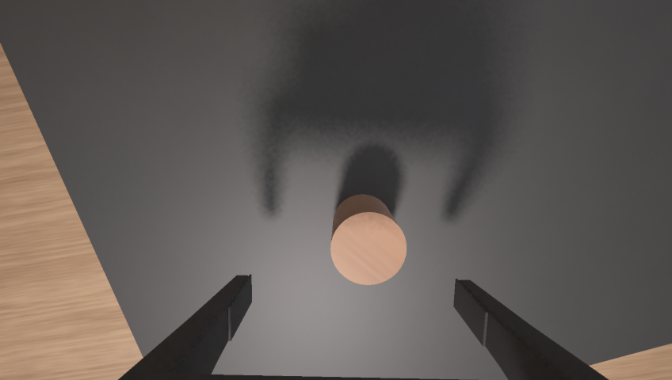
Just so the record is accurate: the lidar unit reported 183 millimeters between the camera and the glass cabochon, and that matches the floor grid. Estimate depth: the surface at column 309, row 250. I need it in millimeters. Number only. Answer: 215
